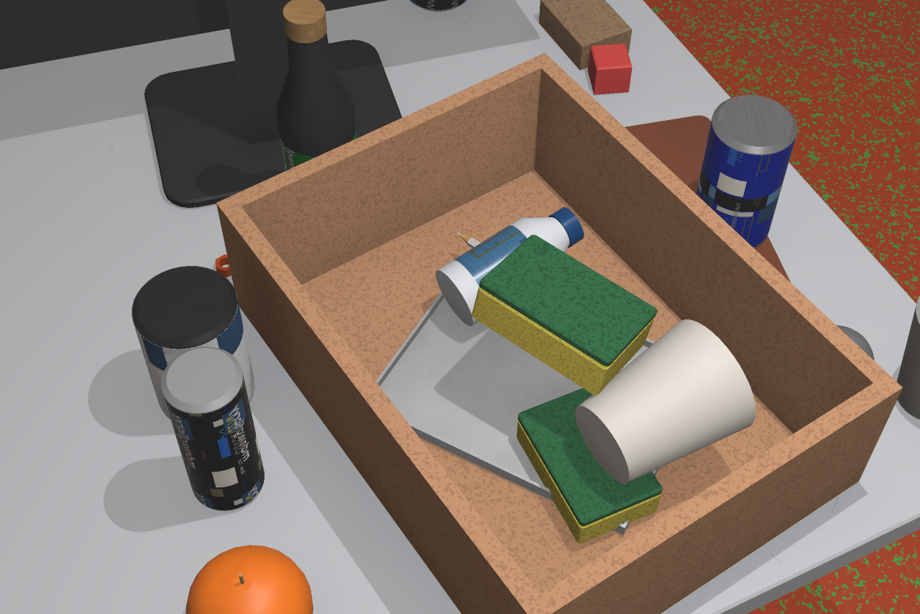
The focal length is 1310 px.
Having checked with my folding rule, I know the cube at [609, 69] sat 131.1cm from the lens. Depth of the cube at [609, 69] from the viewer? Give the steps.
Distance from the camera: about 131.1 cm (given)
No estimate is needed, so the answer is 131.1 cm.
